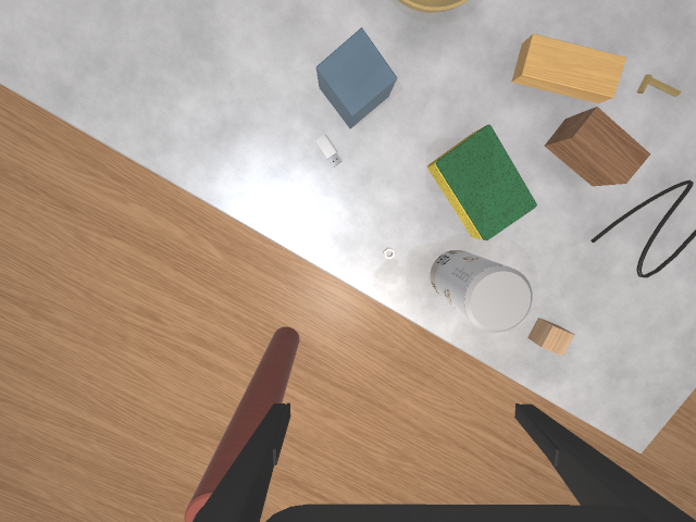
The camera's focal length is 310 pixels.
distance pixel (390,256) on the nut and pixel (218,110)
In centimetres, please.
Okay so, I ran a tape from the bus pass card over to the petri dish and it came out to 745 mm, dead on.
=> The segment joining pixel (390,256) on the nut and pixel (218,110) has a length of 27.4 centimeters.
